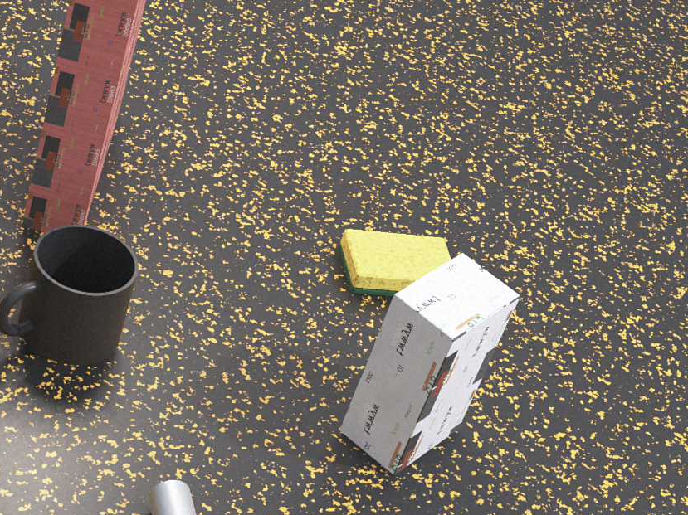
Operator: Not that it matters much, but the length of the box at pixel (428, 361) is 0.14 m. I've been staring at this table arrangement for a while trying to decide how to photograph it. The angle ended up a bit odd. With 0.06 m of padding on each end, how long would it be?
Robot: 0.26 m
